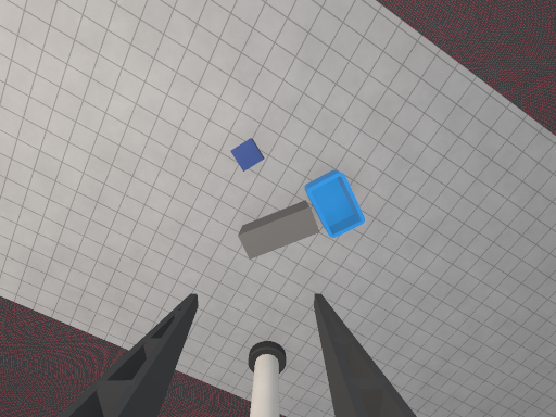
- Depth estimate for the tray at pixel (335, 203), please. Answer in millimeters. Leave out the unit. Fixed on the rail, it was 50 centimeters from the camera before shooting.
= 500
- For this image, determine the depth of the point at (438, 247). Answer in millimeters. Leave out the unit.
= 532
